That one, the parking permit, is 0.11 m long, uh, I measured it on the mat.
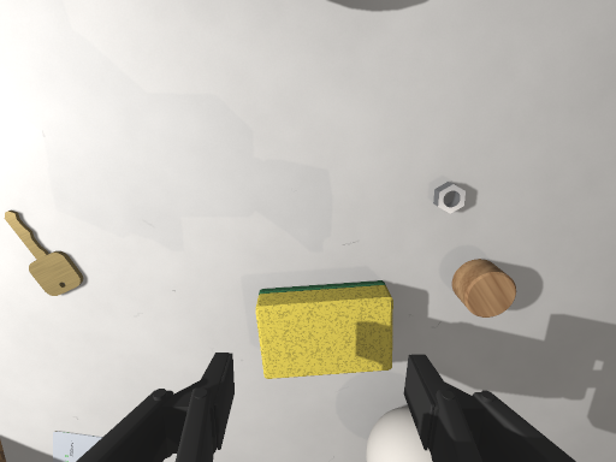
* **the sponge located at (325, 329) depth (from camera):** 0.22 m
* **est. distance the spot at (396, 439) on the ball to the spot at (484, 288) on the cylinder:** 0.12 m
